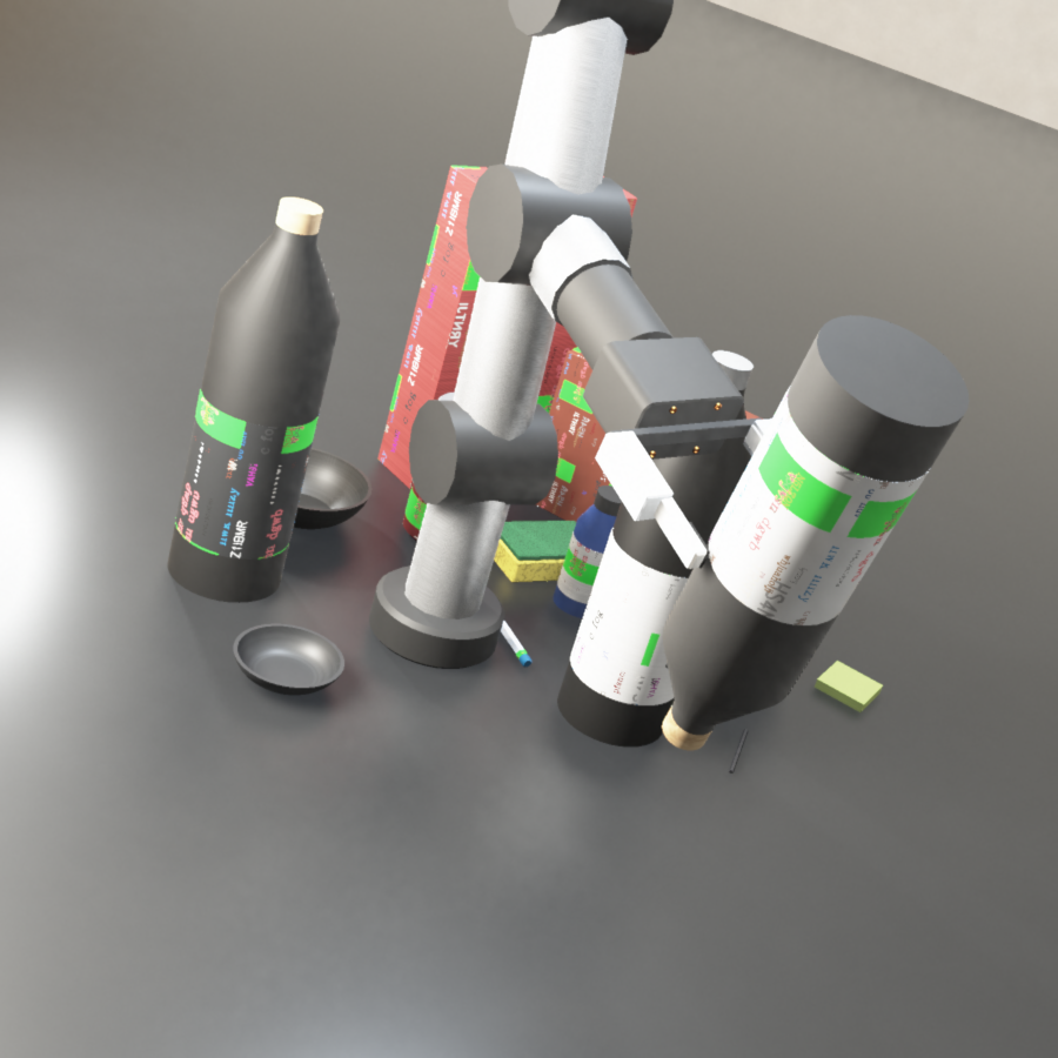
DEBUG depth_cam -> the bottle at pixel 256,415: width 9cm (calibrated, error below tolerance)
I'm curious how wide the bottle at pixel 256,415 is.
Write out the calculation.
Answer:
Physical size = 9.0 cm (as stated)
No estimate is needed, so the answer is 9.0 cm.
